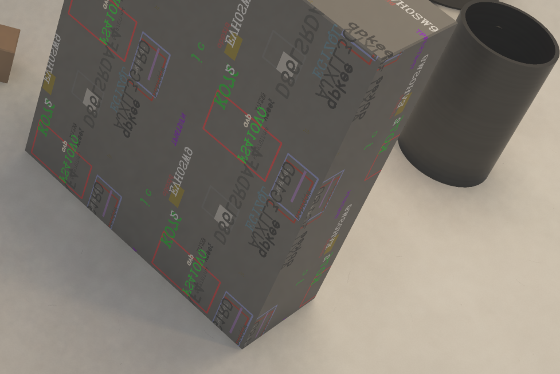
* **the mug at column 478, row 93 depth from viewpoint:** 0.759 m.
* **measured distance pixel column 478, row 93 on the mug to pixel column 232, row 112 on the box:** 0.23 m.
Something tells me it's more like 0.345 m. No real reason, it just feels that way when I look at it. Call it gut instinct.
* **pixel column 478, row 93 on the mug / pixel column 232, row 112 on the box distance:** 0.23 m.
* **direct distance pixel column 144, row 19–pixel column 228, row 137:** 0.072 m.
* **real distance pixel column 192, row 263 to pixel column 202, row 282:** 0.012 m.
